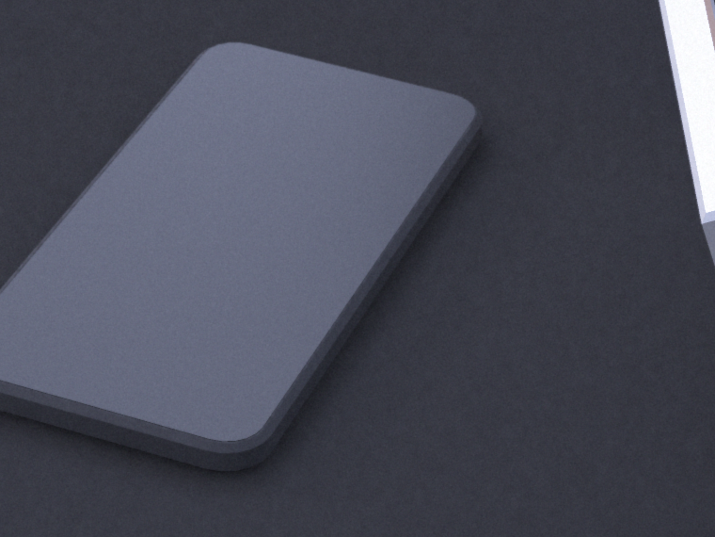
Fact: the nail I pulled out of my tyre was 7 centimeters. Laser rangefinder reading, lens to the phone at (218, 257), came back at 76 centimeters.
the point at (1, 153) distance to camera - 81 centimeters.
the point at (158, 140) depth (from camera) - 80 centimeters.
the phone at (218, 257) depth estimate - 76 centimeters.
